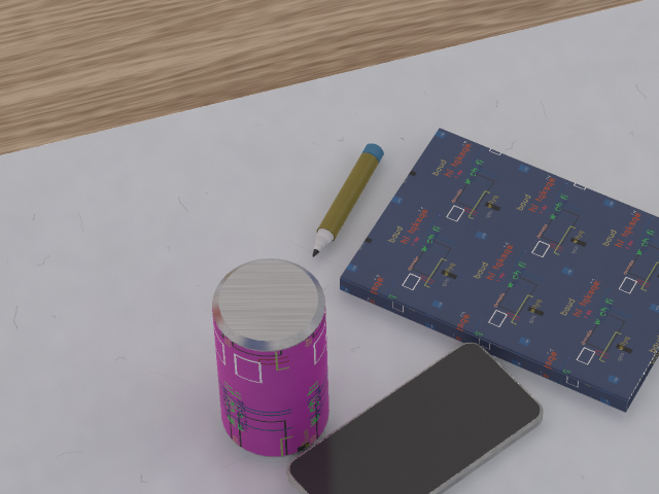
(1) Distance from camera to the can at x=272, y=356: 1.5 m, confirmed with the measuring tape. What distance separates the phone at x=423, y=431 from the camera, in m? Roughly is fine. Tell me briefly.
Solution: The camera sees the phone at x=423, y=431 at a depth of 1.6 m.
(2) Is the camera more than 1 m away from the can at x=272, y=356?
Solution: yes
